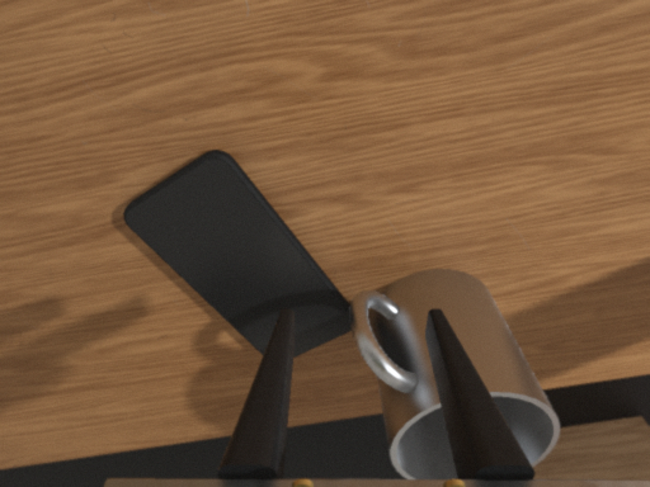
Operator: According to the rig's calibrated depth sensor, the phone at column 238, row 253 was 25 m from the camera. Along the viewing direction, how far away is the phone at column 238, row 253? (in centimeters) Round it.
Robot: About 25cm, going by the photo. Is 25 m a typo?
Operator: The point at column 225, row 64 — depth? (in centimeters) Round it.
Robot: 20cm.
